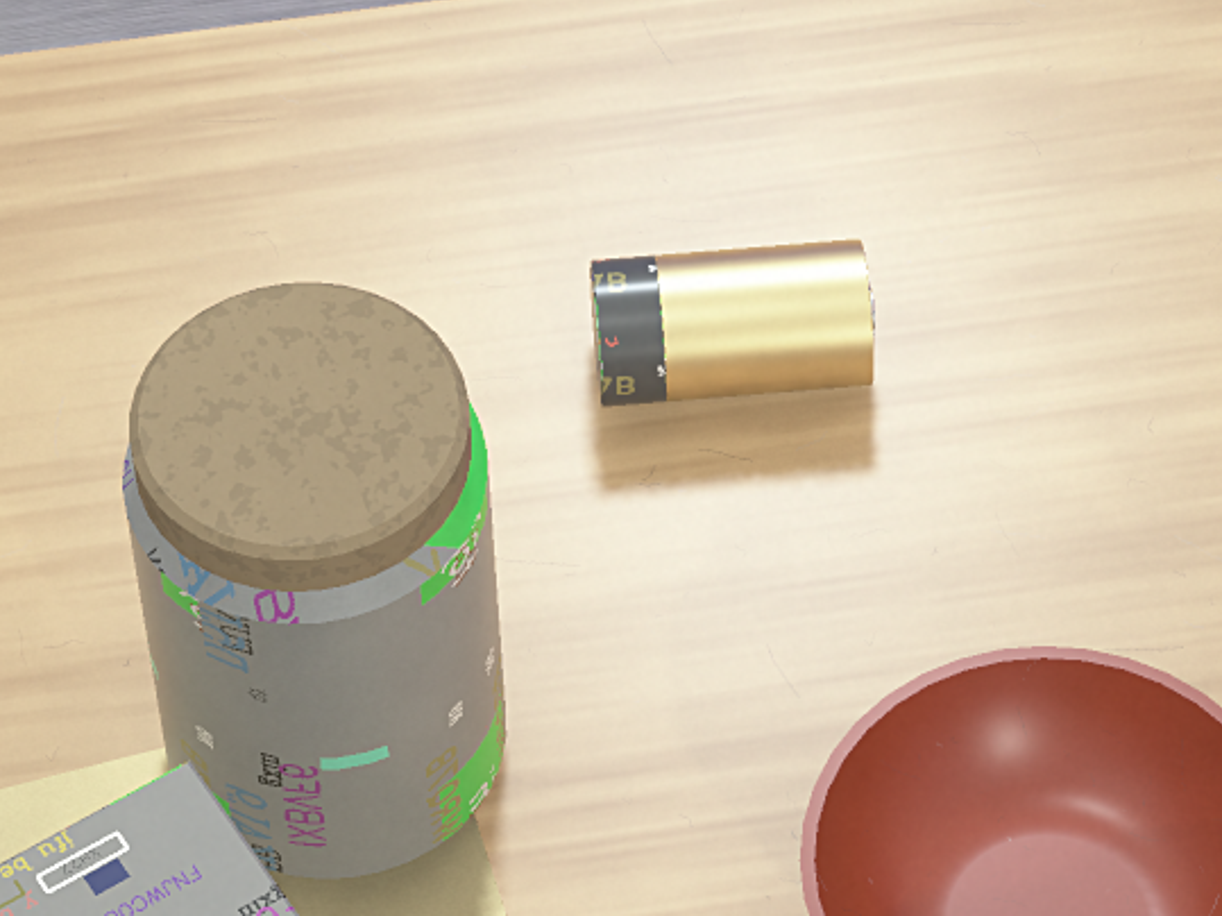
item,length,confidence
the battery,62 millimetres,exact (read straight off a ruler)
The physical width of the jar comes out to 71 millimetres.
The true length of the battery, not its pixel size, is 62 millimetres.
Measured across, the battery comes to 32 millimetres.
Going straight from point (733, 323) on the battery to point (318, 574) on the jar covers 172 millimetres.
